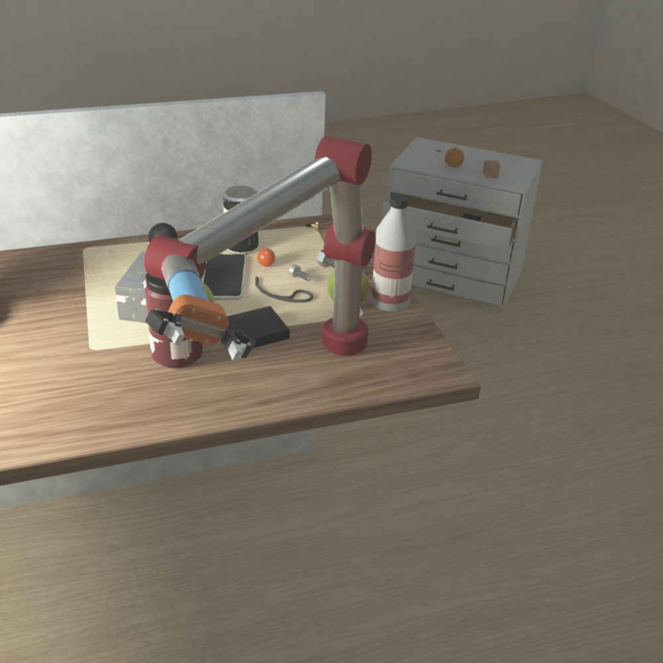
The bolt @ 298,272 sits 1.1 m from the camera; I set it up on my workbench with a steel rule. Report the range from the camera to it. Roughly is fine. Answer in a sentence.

Seen from the camera, the bolt @ 298,272 lies at a depth of 1.1 m.

